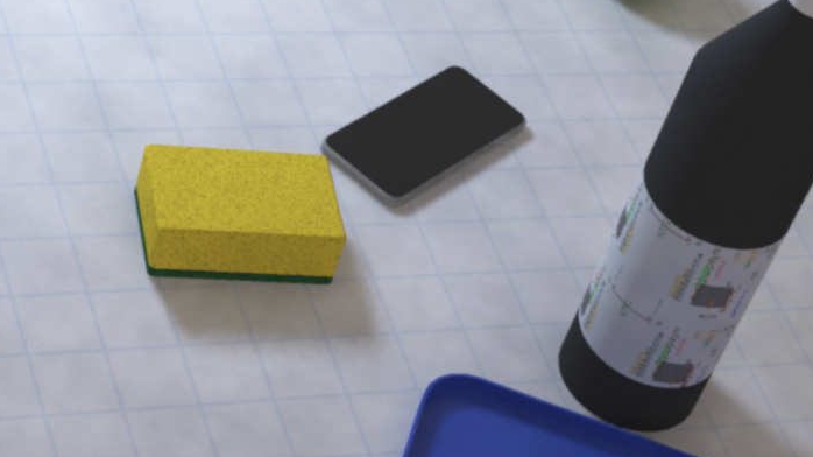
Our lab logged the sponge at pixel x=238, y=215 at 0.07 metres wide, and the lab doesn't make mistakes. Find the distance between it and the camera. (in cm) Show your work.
Actual size ≈ 7.0 cm (as stated)
Edges: (237, 280), (243, 151)
Apparent size = sqrt((243 - 237)^2 + (280 - 151)^2) = 129 px
Focal length ≈ 2380 px
Depth = focal length * actual size / apparent size = 2380 * 7.0 / 129 = 129.1 cm
